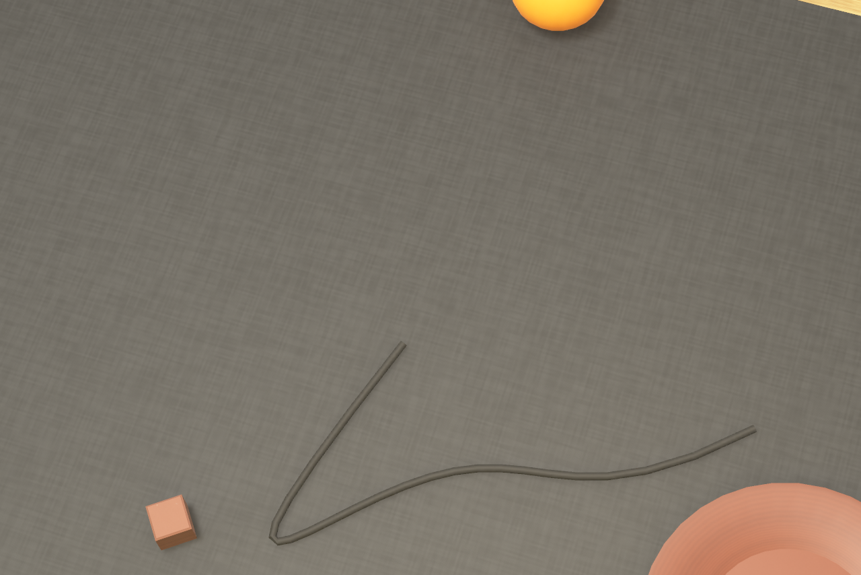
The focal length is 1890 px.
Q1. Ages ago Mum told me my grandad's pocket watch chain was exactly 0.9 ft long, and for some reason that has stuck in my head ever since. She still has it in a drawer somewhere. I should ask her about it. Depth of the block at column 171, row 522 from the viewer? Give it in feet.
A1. Close to 4.5 ft.

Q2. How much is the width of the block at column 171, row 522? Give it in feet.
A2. I'd say 0.1 ft.

